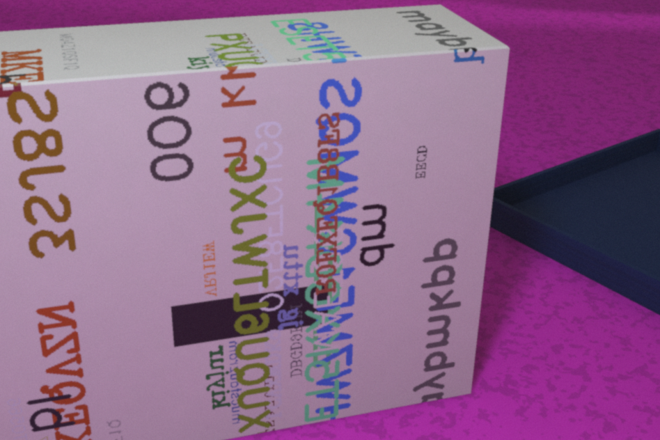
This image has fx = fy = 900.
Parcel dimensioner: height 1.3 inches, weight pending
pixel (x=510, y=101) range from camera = 28.4 inches
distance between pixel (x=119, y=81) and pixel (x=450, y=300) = 6.3 inches
